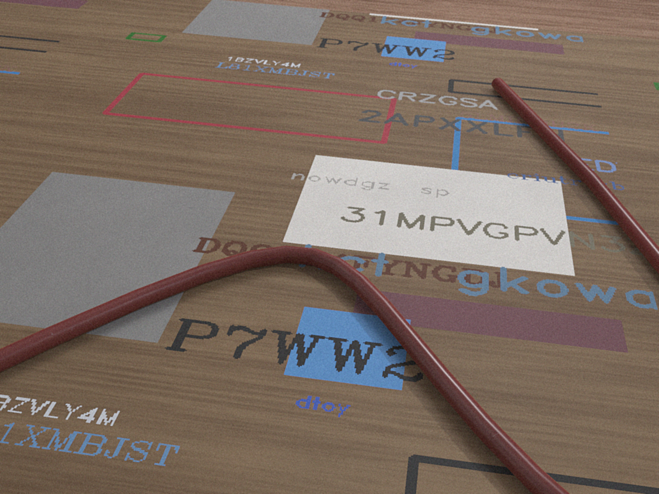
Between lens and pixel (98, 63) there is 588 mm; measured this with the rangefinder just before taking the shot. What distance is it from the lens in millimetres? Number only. 588
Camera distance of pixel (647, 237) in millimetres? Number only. 413
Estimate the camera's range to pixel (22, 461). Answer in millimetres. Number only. 287
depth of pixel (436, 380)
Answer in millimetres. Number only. 323
